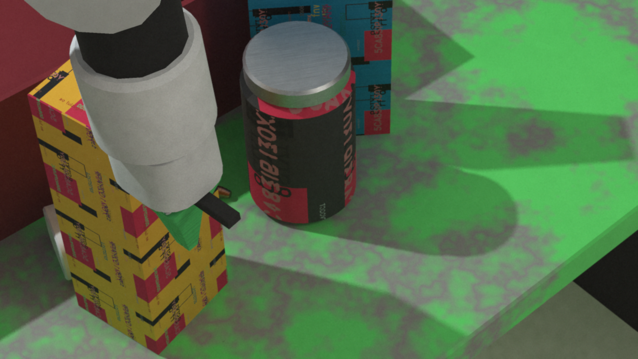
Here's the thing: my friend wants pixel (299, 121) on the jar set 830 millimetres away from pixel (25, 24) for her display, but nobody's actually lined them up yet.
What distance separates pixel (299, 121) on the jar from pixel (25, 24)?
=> 324 millimetres
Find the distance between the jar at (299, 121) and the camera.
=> 925 millimetres
